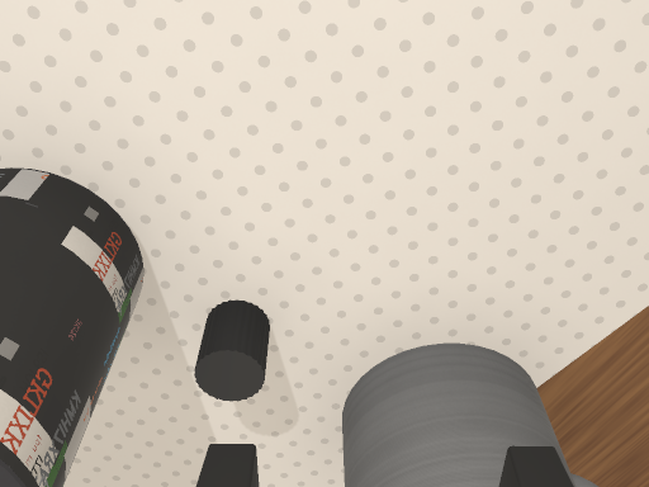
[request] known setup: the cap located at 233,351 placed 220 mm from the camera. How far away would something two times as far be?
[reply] That would be 440 mm.
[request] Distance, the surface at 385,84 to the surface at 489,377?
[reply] 120 mm
